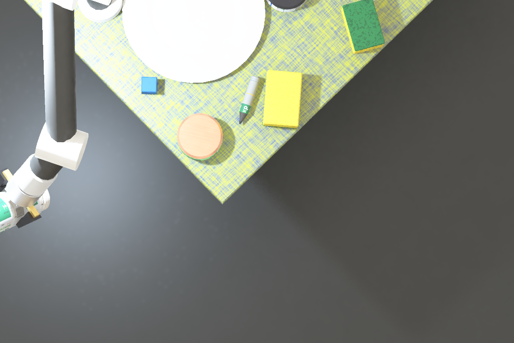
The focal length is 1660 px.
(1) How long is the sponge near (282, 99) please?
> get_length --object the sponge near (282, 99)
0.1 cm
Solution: About 0.1 m, going by the photo. Is 0.1 cm a typo?
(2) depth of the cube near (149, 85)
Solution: 3.08 m.
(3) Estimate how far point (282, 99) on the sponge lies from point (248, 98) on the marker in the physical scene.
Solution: 0.06 m.
